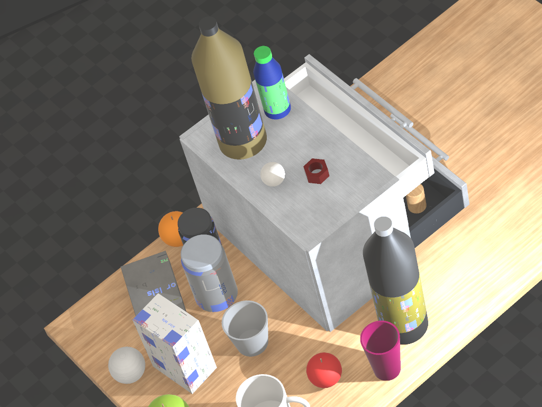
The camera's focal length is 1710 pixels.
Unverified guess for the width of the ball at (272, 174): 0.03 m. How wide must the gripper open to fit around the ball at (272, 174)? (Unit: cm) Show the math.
Depth ≈ 296.1 cm
Endpoints: (260, 174), (284, 174)
Size in the image = 284 - 260 = 24 px
True size = depth · size in the image / focal length = 296.1 · 24 / 1710 = 4.2 cm
